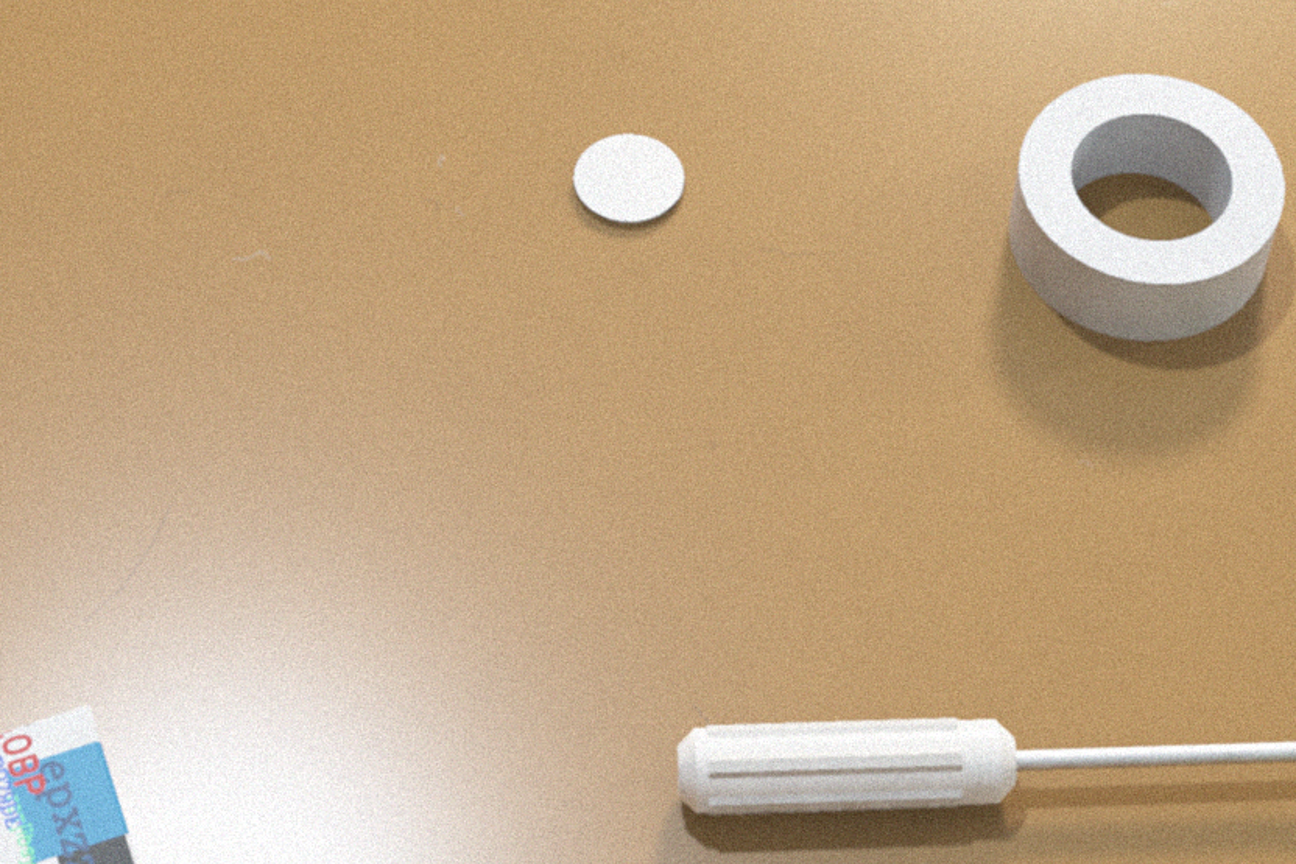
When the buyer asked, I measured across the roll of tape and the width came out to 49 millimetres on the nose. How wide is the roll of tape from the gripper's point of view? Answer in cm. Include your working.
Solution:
Physical span = 4.9 cm, as given
Answer: 4.9 cm
